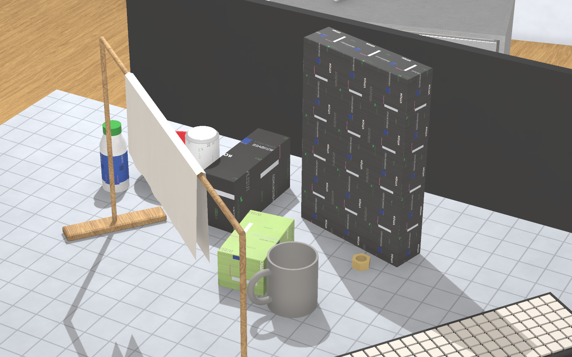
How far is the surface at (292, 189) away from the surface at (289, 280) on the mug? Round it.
Approx. 1 ft
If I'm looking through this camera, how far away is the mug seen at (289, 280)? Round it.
Approx. 6 ft
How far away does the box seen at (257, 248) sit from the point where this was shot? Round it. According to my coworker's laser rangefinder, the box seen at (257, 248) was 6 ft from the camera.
6 ft
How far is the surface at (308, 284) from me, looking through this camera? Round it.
Approx. 6 ft
